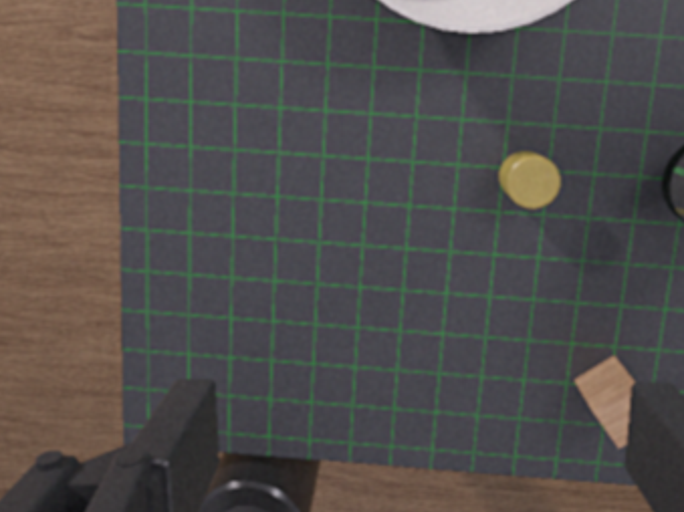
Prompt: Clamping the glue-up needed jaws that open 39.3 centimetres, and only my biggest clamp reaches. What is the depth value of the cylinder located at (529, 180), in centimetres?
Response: ~40.3 cm.

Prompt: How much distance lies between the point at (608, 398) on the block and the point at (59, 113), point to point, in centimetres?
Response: ~113.4 cm.

